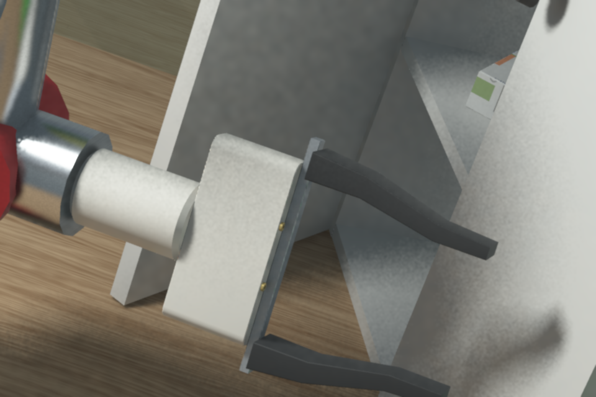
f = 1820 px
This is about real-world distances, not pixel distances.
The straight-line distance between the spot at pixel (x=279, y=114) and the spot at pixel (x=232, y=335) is 32.4 centimetres.
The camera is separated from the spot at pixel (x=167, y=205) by 96.5 centimetres.
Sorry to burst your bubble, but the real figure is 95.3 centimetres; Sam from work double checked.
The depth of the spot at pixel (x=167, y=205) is 95.3 centimetres.
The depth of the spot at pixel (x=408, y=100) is 134.7 centimetres.
